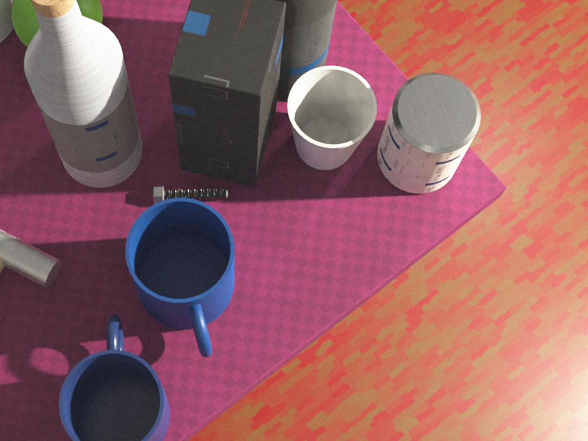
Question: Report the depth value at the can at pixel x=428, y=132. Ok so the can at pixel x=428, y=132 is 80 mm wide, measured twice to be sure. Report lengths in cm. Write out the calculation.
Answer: Physical size ≈ 8.0 cm, as given
Endpoints: (388, 114), (465, 152)
Apparent size = √((465 − 388)² + (152 − 114)²) = 86 px
Focal length ≈ 1080 px
Distance = focal length × physical size ÷ apparent size = 1080 × 8.0 ÷ 86 = 100.5 cm
